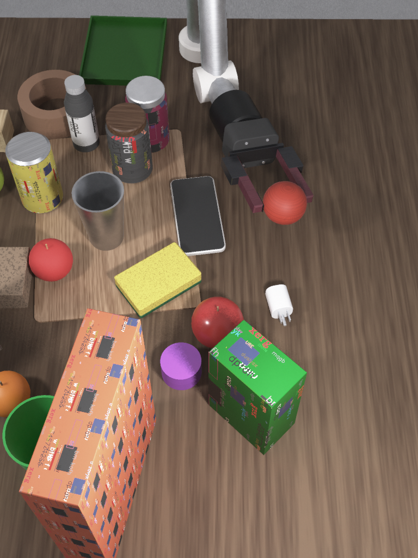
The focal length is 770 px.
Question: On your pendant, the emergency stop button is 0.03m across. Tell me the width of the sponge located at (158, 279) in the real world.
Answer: 0.074m.

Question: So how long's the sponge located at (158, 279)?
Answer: 0.111m.

